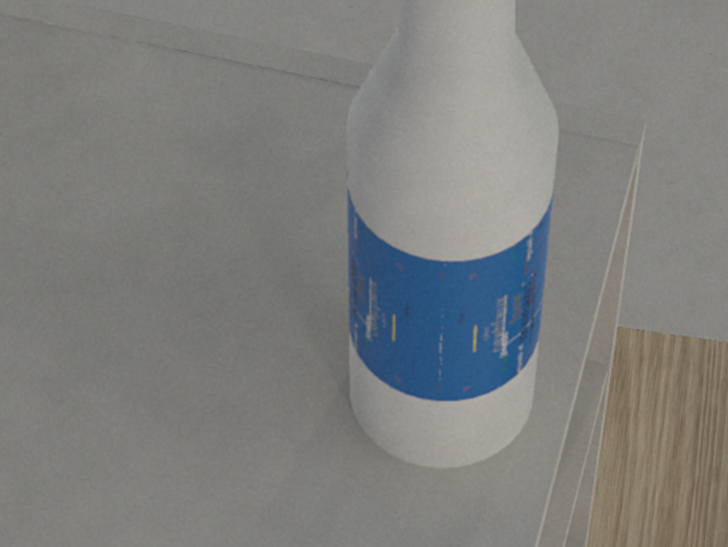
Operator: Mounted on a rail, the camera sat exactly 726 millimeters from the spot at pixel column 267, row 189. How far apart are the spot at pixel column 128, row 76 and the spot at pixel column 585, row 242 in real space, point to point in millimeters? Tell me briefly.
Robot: It comes to 140 millimeters.
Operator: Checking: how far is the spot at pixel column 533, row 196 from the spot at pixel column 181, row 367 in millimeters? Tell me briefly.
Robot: 139 millimeters
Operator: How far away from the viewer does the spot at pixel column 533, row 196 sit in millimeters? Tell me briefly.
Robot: The camera is 593 millimeters from the spot at pixel column 533, row 196.
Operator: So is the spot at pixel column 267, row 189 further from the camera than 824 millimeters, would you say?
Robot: no
